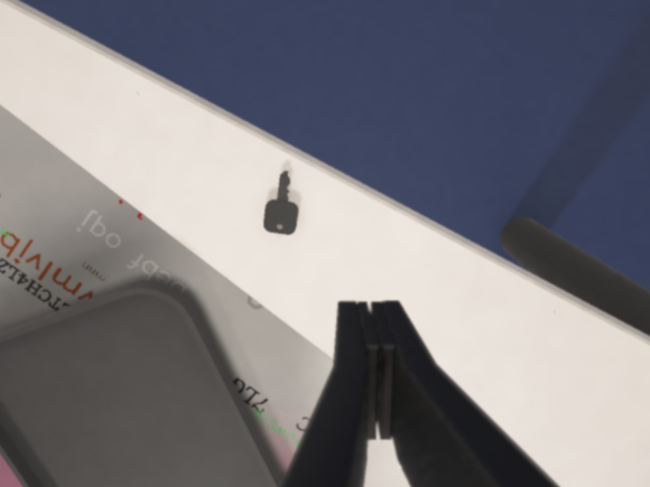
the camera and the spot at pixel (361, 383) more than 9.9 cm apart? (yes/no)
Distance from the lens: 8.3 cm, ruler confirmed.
No
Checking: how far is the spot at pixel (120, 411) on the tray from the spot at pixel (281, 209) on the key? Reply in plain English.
The direct distance between the spot at pixel (120, 411) on the tray and the spot at pixel (281, 209) on the key works out to 19.9 cm.
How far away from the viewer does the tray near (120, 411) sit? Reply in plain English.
The camera is separated from the tray near (120, 411) by 35.5 cm.
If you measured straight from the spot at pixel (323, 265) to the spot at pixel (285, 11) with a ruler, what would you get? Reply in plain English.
As the crow flies, the spot at pixel (323, 265) to the spot at pixel (285, 11) is 83.1 cm.
